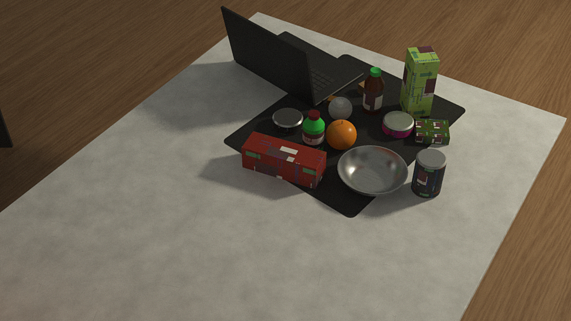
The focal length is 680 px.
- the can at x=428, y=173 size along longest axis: 0.13 m.
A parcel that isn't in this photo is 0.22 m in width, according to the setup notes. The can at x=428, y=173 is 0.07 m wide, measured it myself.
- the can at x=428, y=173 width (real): 0.07 m.
